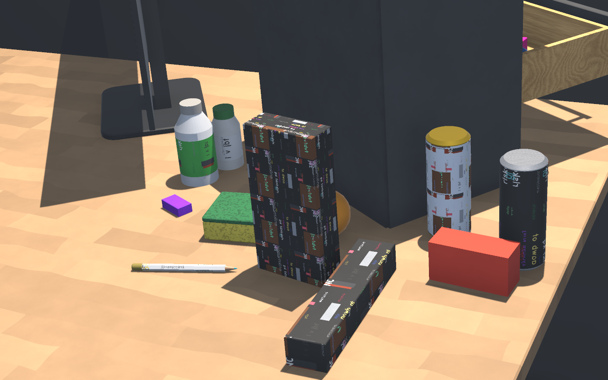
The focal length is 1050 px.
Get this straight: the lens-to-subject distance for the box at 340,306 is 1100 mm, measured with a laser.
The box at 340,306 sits 1100 mm from the camera.
